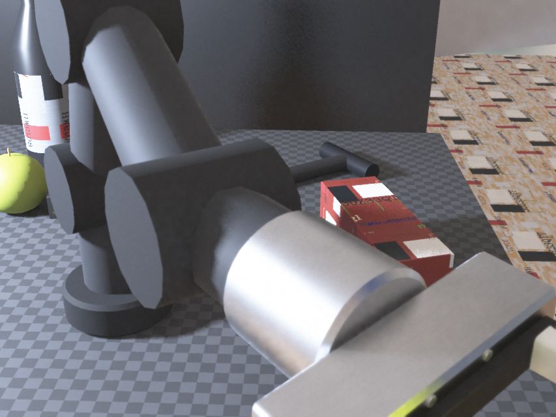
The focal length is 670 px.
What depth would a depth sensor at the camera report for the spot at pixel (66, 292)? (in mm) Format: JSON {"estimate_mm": 627}
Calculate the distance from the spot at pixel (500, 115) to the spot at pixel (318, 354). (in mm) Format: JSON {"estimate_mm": 3786}
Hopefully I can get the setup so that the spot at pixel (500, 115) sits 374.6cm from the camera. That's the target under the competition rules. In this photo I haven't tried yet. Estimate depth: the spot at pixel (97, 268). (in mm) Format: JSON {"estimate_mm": 612}
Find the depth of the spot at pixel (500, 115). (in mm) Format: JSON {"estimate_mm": 3792}
